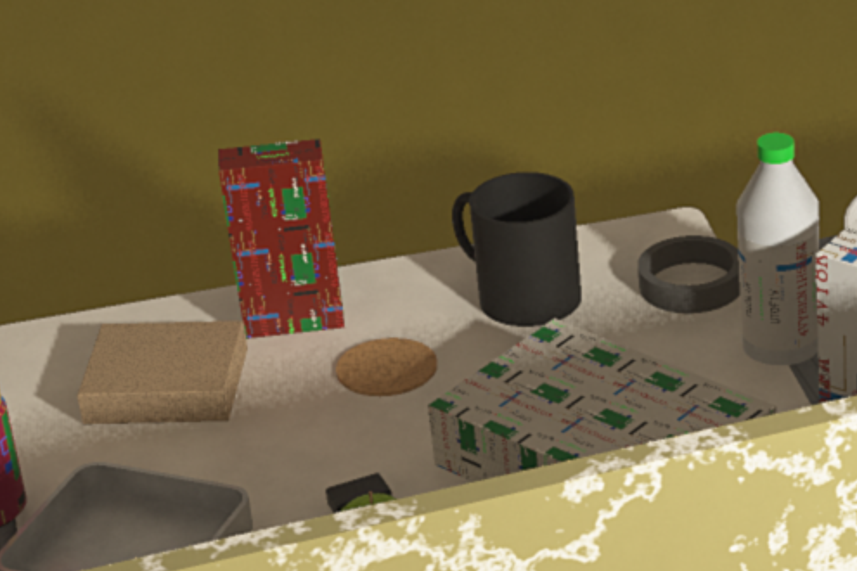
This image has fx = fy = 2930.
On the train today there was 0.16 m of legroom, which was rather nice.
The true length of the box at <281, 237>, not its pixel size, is 0.17 m.
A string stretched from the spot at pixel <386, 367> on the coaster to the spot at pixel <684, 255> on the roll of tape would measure 0.3 m.
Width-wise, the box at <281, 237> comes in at 0.09 m.
